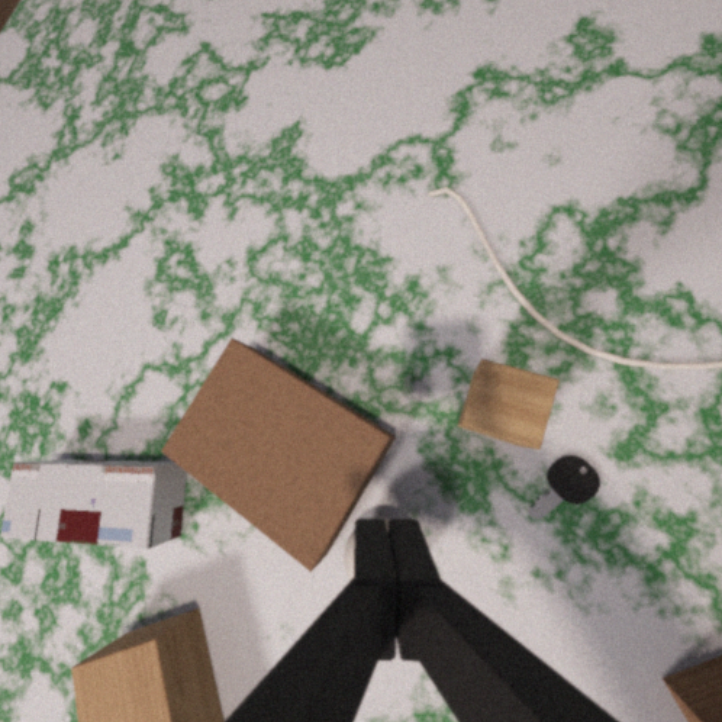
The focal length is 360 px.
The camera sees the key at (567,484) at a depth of 19.2 cm.
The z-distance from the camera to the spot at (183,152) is 30.2 cm.
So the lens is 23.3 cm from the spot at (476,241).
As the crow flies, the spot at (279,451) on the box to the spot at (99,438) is 16.1 cm.
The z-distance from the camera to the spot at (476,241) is 23.3 cm.
